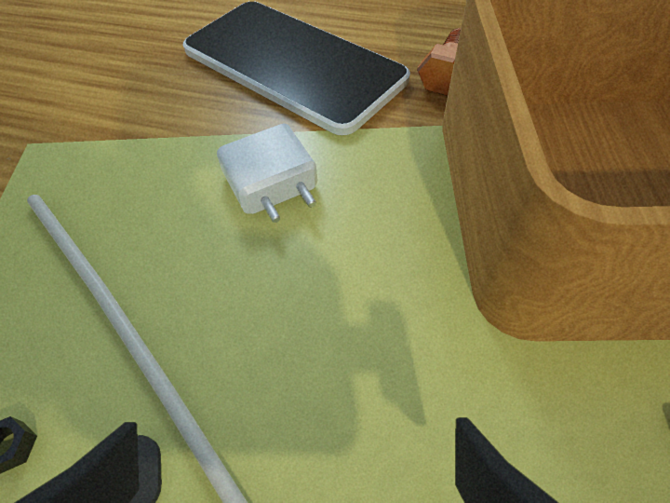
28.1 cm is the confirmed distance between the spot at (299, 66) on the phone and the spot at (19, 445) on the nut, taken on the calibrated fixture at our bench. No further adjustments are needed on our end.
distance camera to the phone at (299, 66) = 34 cm
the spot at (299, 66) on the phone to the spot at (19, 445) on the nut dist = 28.1 cm
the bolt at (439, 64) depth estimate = 31.3 cm
